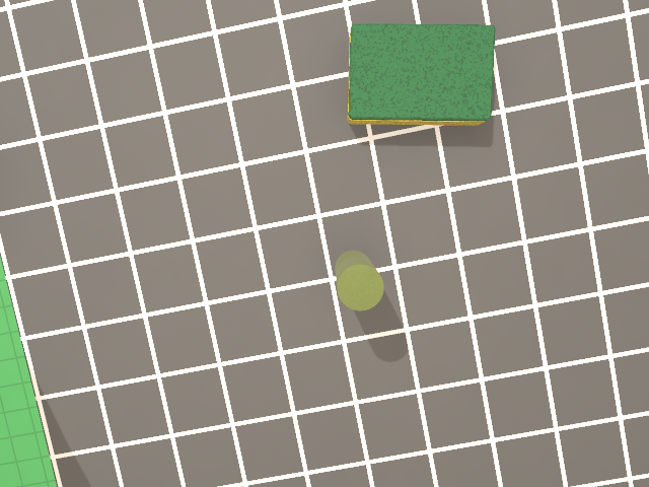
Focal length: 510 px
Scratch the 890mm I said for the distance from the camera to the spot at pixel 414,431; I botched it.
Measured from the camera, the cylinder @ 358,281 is 262mm away.
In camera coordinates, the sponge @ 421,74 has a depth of 305mm.
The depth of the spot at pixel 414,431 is 349mm.
